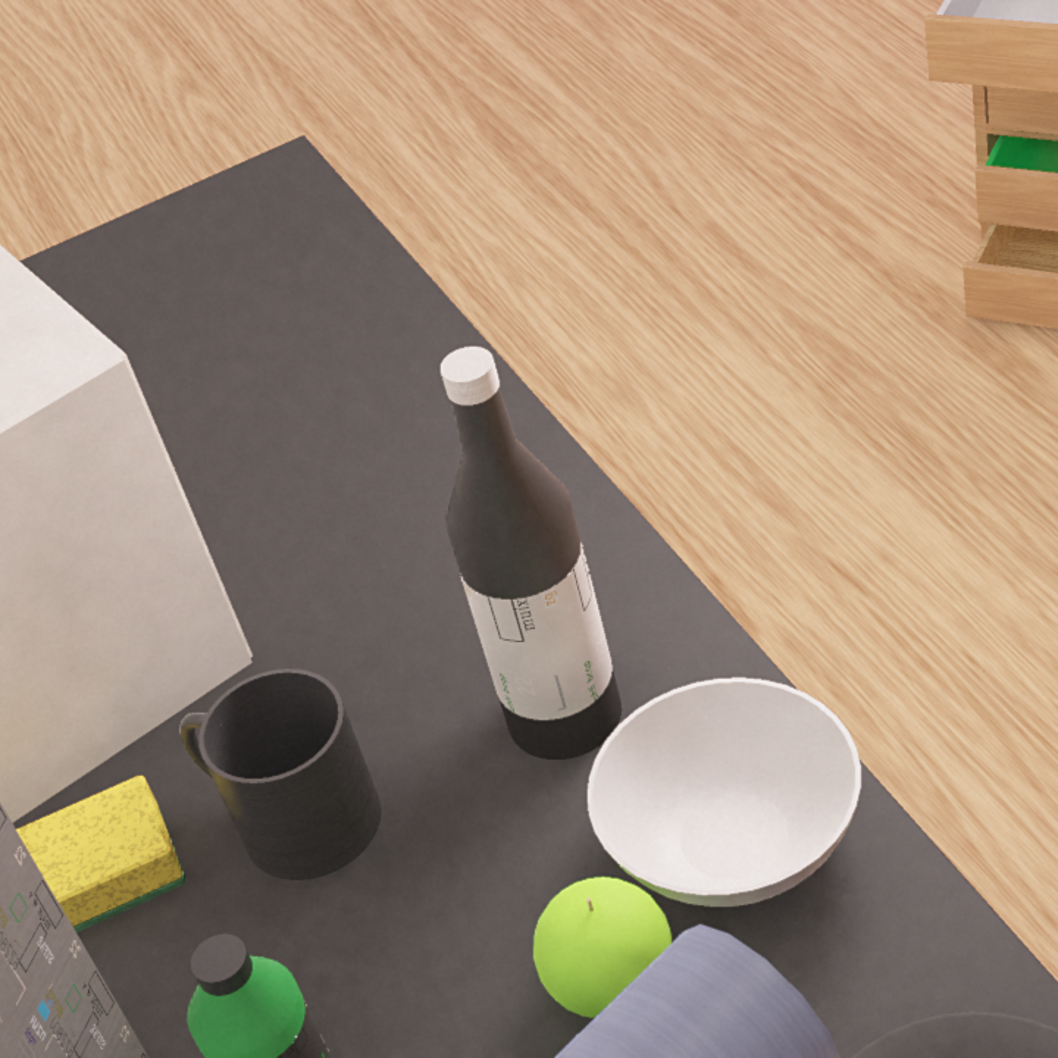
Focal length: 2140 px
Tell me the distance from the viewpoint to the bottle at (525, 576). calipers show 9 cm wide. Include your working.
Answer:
Physical size = 9.0 cm, as given
Edges: (458, 568), (579, 537)
Size in the image = √((579 - 458)² + (568 - 537)²) = 125 px
Depth = focal length × physical size / size in the image = 2140 × 9.0 / 125 = 154.1 cm
